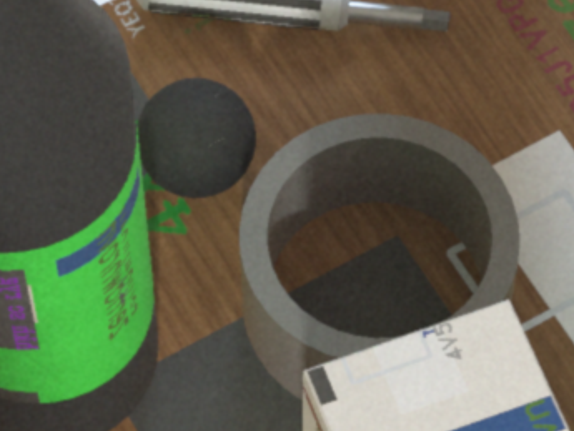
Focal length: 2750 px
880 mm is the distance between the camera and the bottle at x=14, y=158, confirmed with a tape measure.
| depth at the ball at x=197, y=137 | 1089 mm |
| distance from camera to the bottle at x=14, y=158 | 880 mm |
